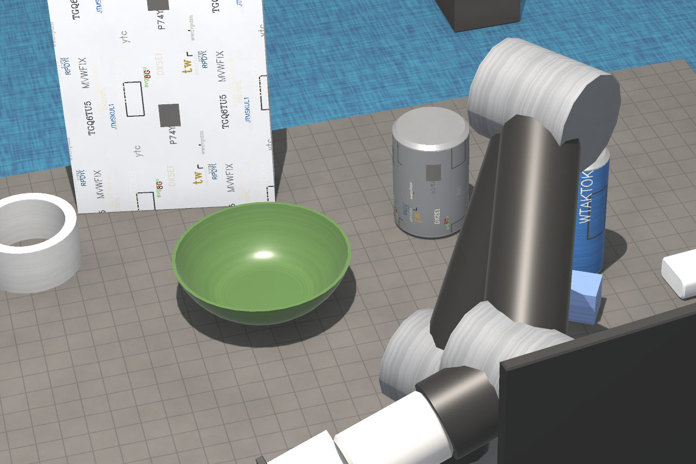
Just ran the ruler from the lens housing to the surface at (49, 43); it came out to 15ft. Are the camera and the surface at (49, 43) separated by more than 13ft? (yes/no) yes
